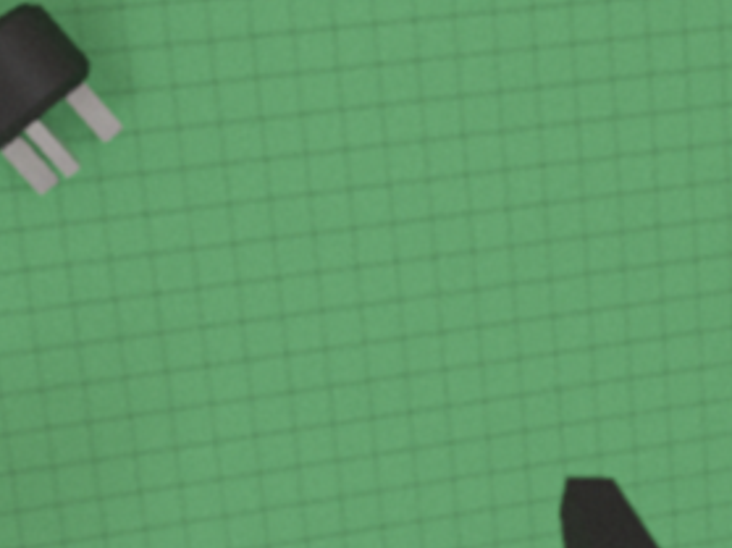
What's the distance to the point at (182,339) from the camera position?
0.287 meters

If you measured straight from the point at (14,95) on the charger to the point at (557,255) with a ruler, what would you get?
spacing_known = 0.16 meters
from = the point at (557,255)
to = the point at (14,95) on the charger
0.16 meters

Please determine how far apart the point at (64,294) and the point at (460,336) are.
0.114 meters

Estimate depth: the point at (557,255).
0.295 meters

